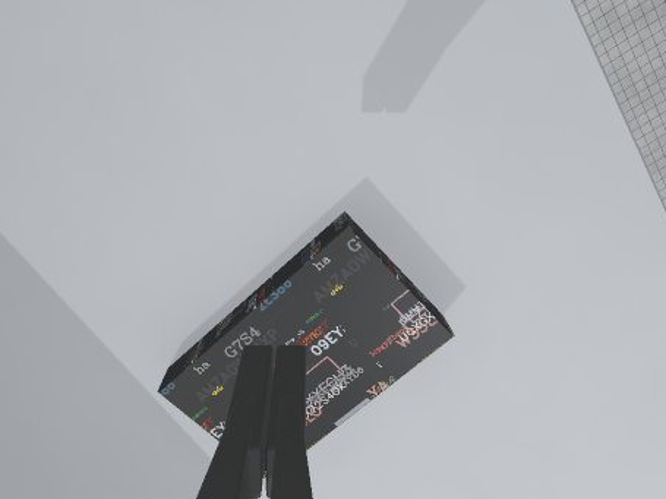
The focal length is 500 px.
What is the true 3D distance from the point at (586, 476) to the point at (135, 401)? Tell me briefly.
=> About 9.7 inches, straight-line.
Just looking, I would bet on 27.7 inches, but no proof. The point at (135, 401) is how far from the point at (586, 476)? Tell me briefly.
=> Around 9.7 inches.
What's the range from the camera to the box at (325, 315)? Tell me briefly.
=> The box at (325, 315) sits about 8.5 inches away.
